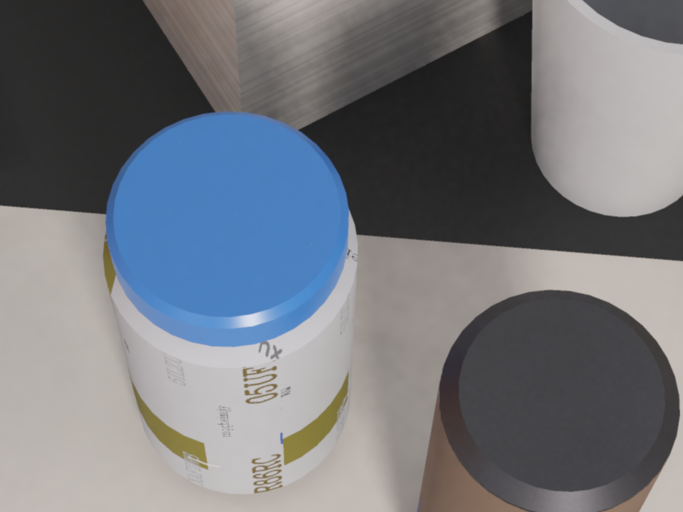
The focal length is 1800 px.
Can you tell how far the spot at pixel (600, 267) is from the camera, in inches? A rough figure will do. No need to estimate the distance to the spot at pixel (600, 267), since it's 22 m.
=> Roughly 22 in. The 22 m figure must have the wrong number or unit.
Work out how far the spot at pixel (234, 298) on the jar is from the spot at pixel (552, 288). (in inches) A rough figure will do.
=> ~6 in
